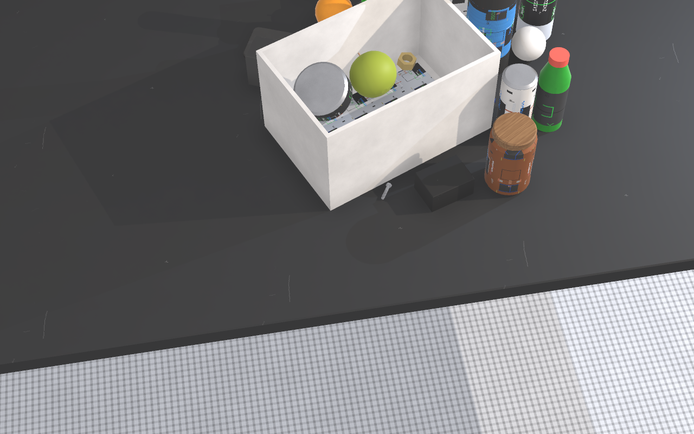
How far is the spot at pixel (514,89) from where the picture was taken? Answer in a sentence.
That's 165 cm.
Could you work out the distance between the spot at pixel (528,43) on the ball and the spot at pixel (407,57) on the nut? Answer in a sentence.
That's roughly 21 cm.
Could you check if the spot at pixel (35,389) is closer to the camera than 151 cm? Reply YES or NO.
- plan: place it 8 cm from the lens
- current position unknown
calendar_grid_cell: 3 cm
NO.
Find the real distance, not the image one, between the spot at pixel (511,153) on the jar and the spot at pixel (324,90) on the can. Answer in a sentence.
I'd say 29 cm.
